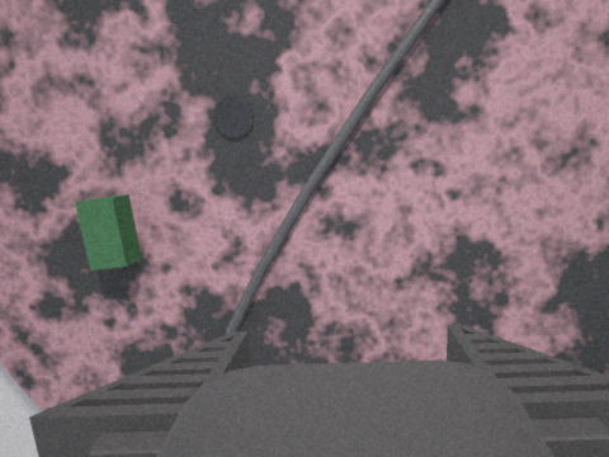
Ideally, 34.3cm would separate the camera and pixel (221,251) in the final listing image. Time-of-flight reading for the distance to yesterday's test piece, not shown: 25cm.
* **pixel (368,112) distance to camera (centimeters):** 22.4
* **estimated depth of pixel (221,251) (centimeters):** 24.7
